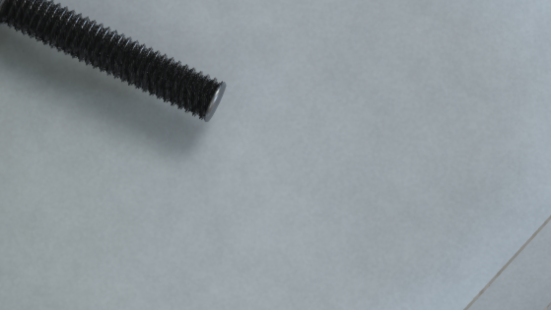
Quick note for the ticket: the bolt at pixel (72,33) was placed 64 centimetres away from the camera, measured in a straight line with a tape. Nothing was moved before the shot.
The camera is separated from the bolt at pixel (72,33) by 64 centimetres.
